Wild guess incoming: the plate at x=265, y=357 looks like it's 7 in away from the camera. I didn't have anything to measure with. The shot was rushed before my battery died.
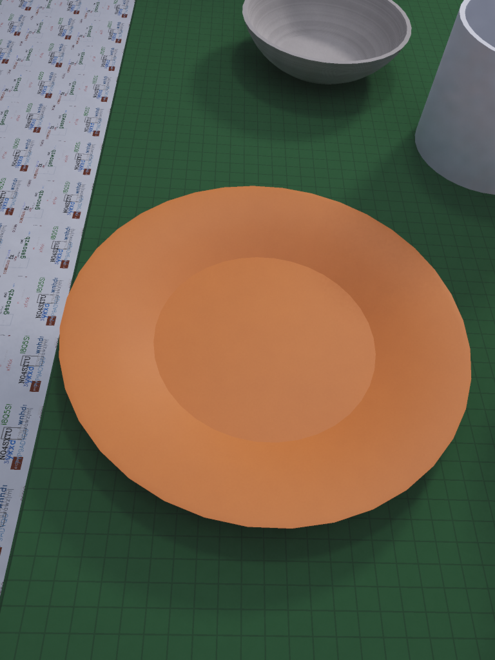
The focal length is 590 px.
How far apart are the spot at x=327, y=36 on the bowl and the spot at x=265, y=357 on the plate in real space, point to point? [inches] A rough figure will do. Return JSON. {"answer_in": 12}
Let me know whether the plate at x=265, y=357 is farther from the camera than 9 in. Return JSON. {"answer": true}
